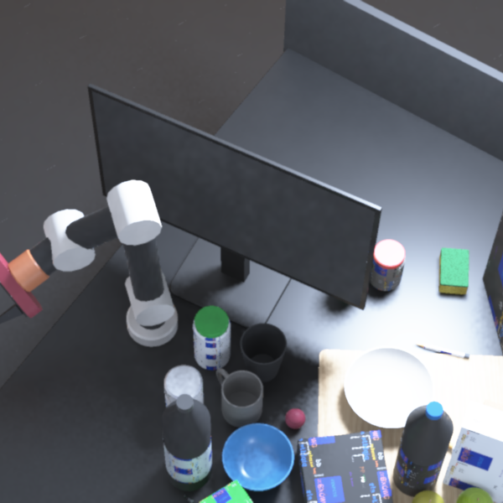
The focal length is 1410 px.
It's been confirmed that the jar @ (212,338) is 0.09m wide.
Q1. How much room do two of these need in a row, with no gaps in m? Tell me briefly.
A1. That comes to 0.18m.

